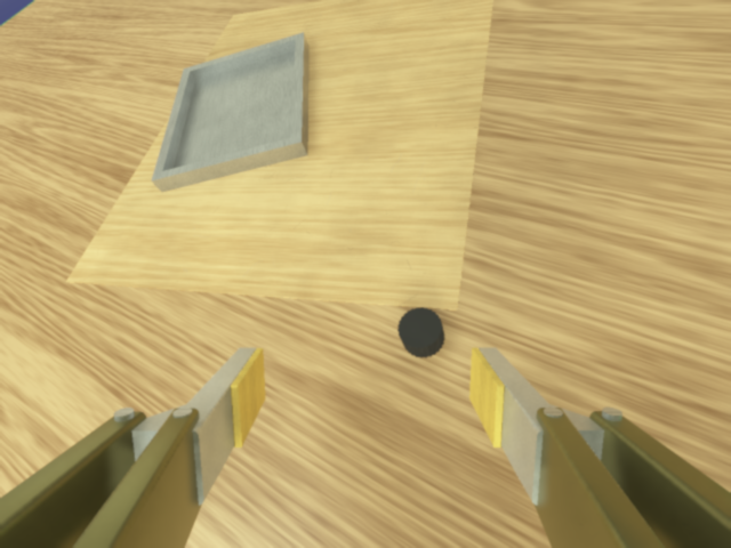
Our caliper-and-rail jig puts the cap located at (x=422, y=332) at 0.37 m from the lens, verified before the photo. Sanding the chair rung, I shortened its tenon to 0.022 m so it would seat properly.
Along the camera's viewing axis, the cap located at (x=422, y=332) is 0.37 m out.
